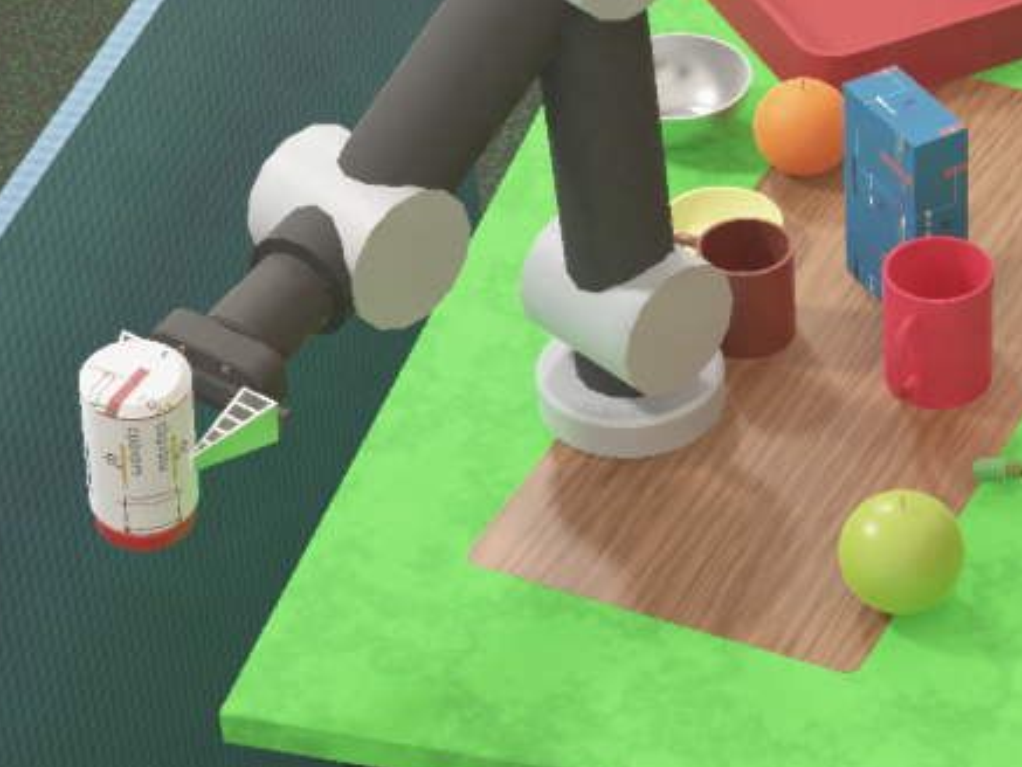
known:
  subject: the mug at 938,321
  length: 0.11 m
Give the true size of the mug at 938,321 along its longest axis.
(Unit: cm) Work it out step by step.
Physical size = 11.0 cm (your figure)
No estimate is needed, so the answer is 11.0 cm.
